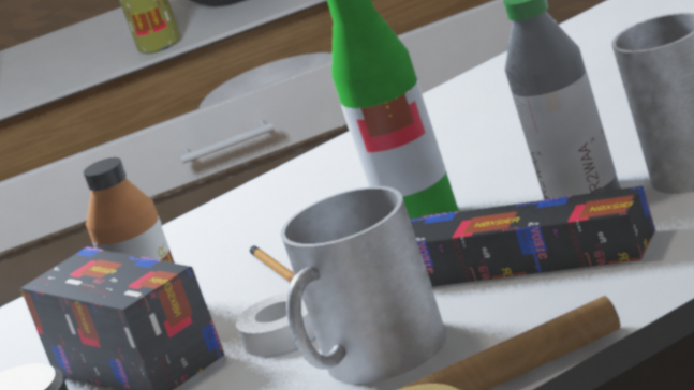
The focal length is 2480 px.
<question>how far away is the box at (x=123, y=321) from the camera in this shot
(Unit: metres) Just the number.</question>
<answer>1.73</answer>
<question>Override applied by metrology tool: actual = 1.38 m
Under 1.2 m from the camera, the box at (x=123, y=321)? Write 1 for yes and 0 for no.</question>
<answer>0</answer>
